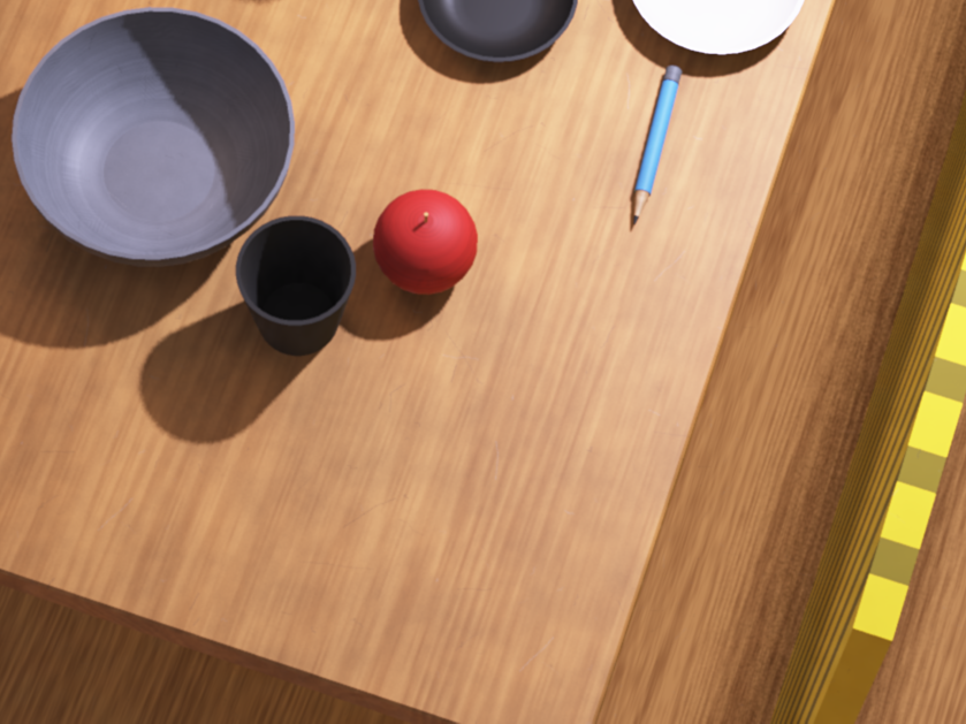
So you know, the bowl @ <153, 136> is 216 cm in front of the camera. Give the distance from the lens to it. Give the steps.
Distance ≈ 216.0 cm (as stated)
No estimate is needed, so the answer is 216.0 cm.
